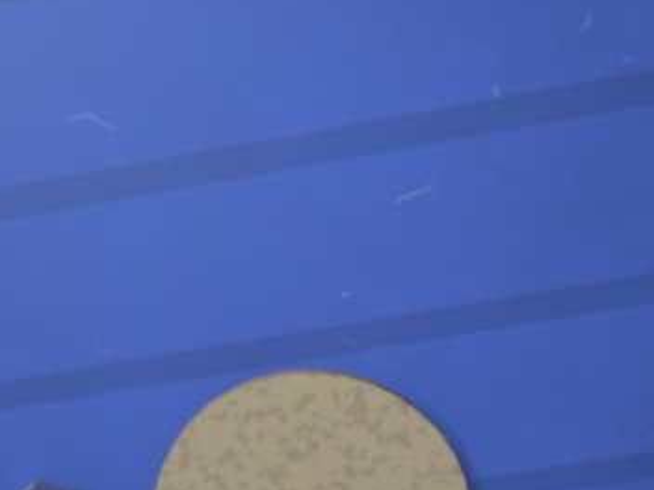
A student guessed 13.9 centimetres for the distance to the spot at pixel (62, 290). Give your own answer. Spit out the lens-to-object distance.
19.6 centimetres
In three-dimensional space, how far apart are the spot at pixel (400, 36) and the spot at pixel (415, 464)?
11.7 centimetres
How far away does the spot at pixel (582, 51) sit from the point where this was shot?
18.7 centimetres
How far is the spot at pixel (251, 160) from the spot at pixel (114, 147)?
3.7 centimetres
